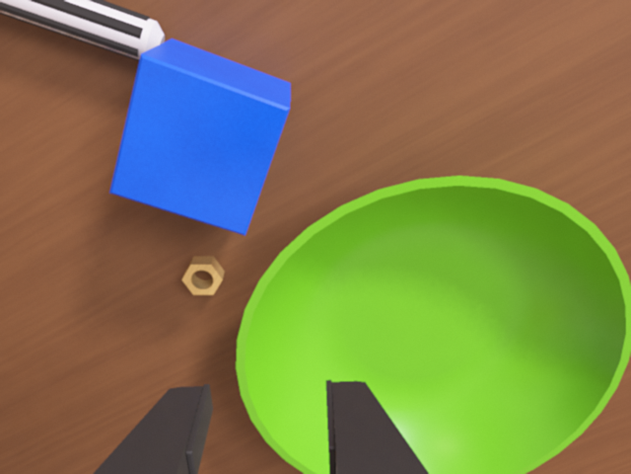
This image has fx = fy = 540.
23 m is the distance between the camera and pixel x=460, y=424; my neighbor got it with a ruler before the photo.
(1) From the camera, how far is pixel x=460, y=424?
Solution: 23 m can't be right. It looks like about 22.6 centimetres.
